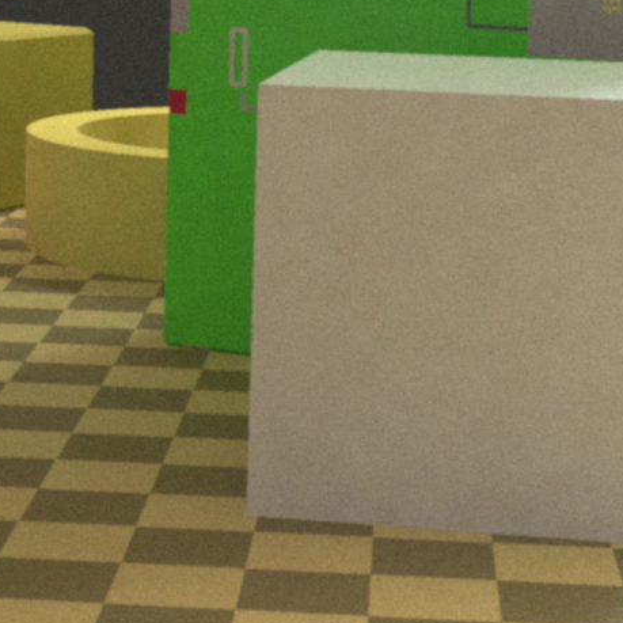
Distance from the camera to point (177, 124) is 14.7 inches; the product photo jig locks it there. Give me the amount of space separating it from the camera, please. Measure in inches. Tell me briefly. 14.7 inches, going by the figure you gave.
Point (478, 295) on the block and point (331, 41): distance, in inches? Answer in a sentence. It comes to 3.8 inches.
